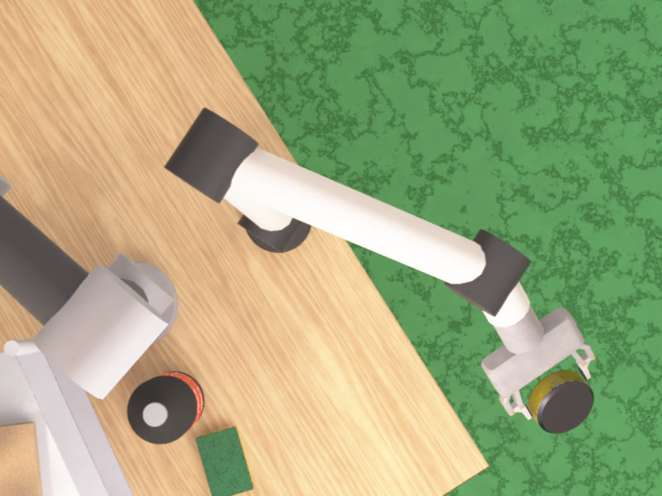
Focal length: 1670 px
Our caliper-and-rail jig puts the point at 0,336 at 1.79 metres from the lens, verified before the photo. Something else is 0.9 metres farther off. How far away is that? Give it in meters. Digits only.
2.69
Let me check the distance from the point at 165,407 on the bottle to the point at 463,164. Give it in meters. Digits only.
1.02
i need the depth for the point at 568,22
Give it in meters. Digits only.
2.5
